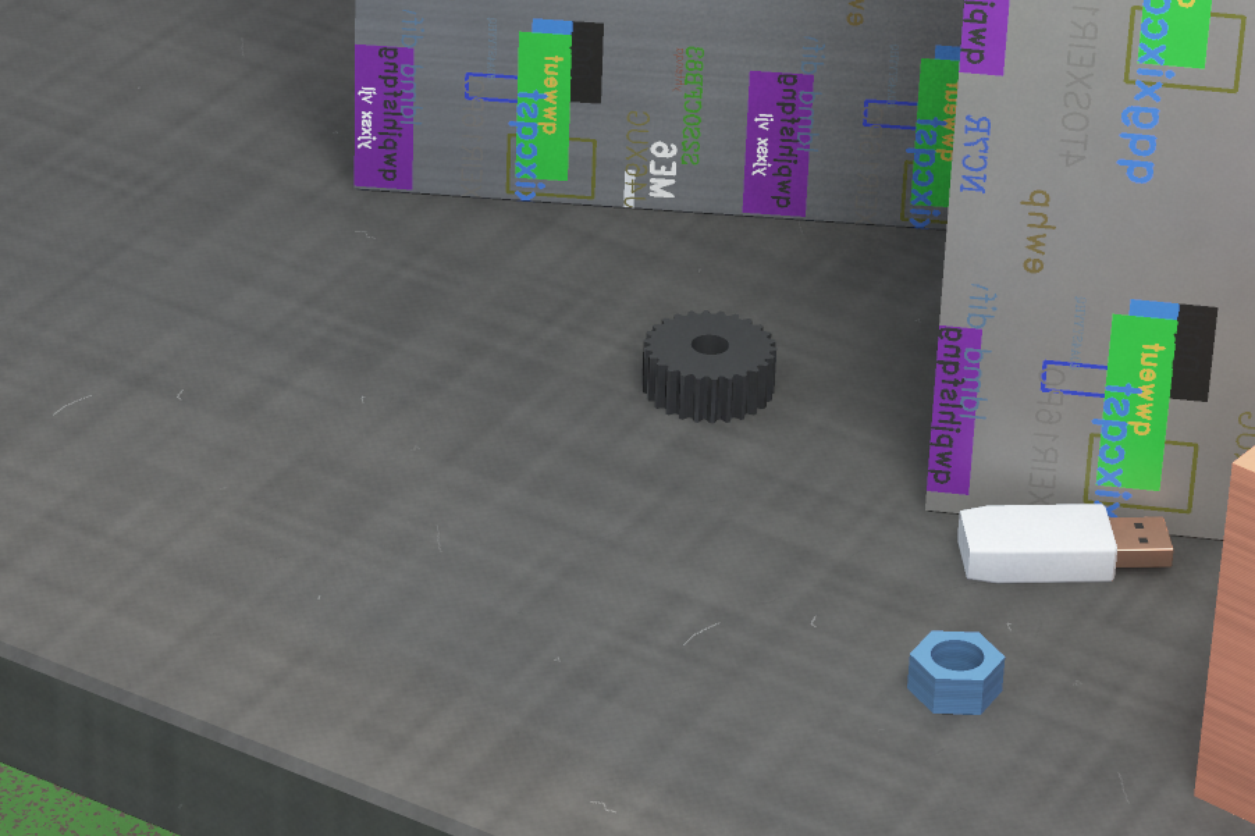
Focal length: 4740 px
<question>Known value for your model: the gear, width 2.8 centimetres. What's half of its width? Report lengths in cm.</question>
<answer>1.4 cm</answer>
